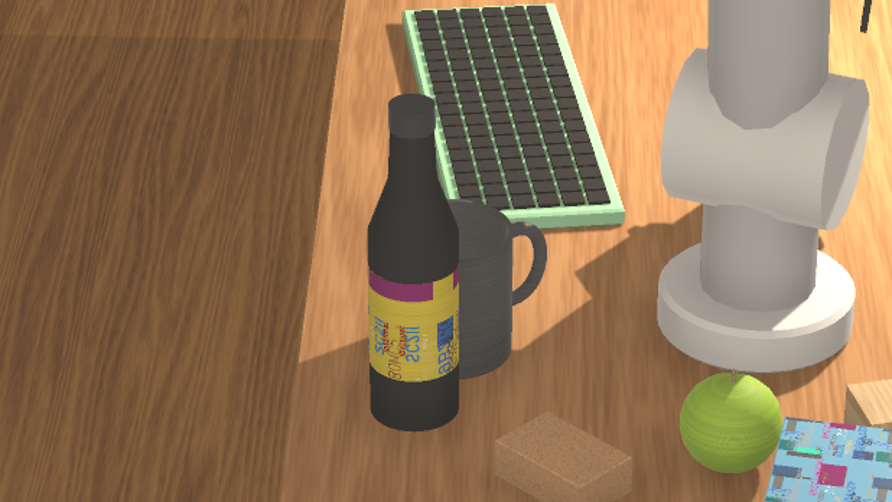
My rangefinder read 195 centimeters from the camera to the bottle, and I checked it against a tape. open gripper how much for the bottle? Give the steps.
Distance: about 195.0 cm (given)
Opposite edges: (368, 262), (458, 262)
Apparent size = 458 - 368 = 90 px
Focal length: about 2990 px
True size = distance * apparent size / focal length = 195.0 * 90 / 2990 = 5.9 cm
